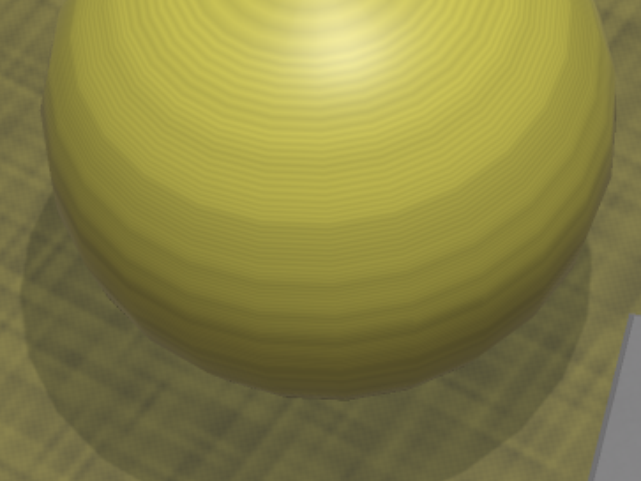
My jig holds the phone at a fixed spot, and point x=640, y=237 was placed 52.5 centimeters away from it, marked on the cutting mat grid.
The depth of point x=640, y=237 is 52.5 centimeters.
